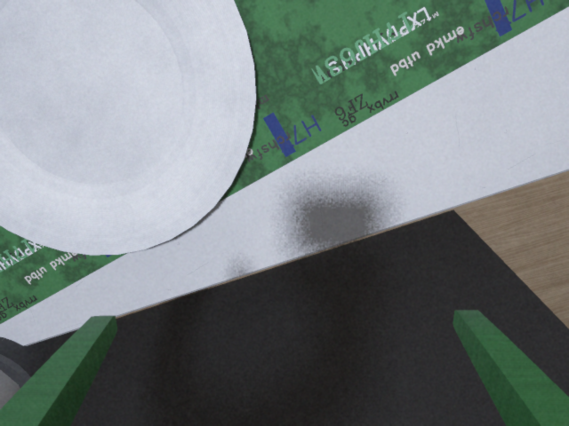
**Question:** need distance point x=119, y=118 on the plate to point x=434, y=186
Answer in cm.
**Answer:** 21.3 centimeters

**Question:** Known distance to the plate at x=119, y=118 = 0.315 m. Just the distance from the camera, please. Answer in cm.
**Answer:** 31.5 centimeters

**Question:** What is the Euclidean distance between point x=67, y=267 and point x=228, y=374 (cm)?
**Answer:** 60 centimeters

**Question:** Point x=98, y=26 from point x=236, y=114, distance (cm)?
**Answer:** 10.2 centimeters

